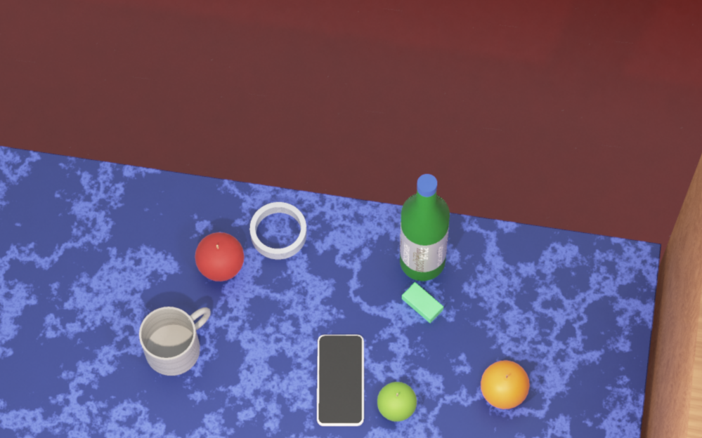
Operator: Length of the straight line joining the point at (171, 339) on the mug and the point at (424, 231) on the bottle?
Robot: 0.46 m
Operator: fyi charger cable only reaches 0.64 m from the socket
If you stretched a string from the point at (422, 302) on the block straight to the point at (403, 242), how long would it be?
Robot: 0.12 m
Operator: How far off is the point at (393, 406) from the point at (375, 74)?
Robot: 1.32 m
